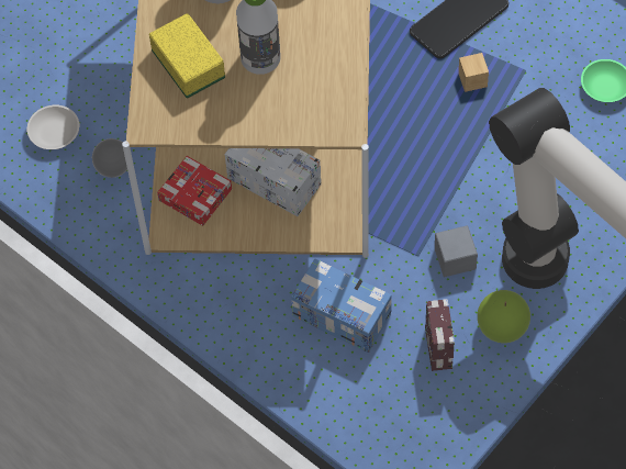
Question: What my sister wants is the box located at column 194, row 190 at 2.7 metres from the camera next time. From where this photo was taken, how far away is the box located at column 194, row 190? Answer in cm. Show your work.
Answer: Real size ≈ 8.5 cm
Endpoints: (170, 176), (219, 204)
Apparent size = √((219 - 170)² + (204 - 176)²) = 56 px
Focal length ≈ 1960 px
Depth = focal length × real size / apparent size = 1960 × 8.5 / 56 = 297.5 cm
